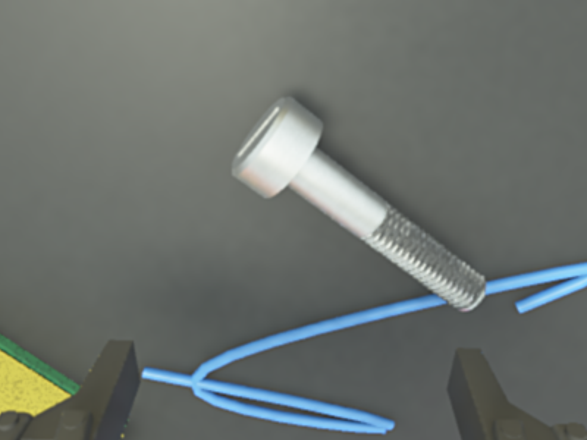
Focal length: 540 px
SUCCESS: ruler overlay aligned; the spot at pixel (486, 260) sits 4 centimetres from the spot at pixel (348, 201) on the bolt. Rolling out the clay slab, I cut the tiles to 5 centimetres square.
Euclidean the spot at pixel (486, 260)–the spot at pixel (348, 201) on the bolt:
4 centimetres
